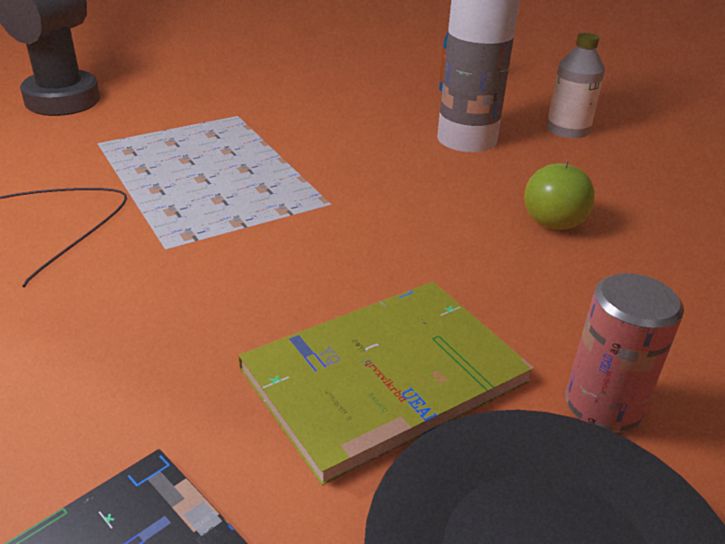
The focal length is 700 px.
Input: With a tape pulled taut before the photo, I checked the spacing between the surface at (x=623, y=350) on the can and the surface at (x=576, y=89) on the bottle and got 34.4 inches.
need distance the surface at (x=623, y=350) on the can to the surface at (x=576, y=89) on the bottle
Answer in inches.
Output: 34.4 inches
